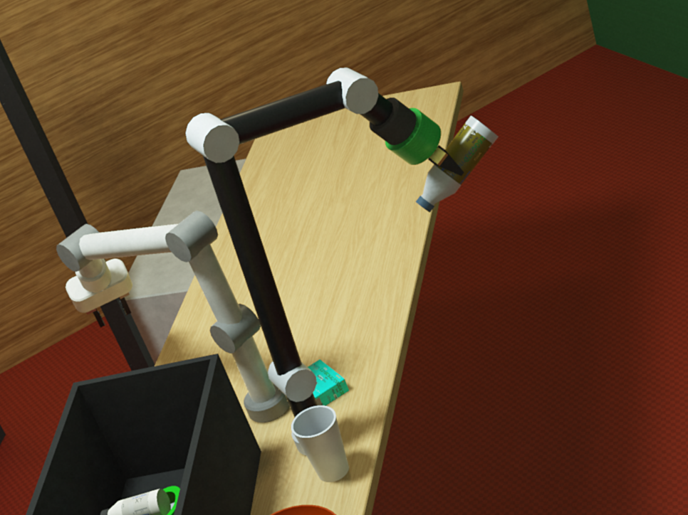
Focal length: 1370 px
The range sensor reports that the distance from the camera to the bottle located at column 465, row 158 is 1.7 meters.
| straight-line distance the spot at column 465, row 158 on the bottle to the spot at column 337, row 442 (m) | 0.4 |
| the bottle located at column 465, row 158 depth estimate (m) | 1.7 |
